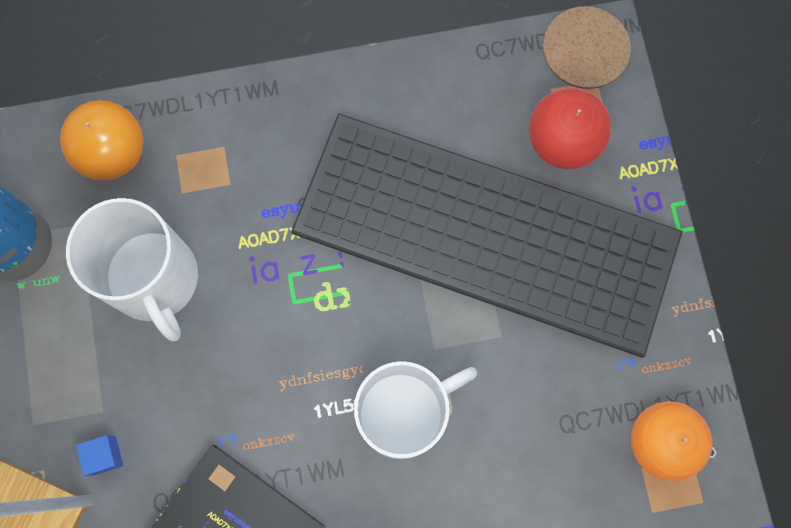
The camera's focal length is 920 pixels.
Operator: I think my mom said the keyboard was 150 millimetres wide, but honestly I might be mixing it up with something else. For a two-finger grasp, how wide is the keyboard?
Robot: About 131 millimetres
